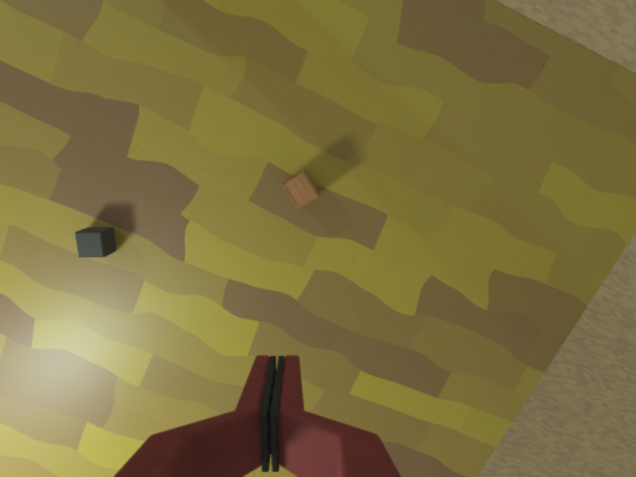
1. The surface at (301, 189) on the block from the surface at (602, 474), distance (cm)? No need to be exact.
approx 184 centimetres
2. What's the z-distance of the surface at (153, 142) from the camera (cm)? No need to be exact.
The camera is 36 centimetres from the surface at (153, 142).
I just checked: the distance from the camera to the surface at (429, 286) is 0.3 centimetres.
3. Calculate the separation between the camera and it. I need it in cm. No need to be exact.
0.3 centimetres can't be right. It looks like about 39 centimetres.
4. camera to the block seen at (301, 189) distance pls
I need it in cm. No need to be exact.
Looks like 34 centimetres.
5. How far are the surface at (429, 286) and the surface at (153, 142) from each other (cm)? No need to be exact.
It comes to 30 centimetres.
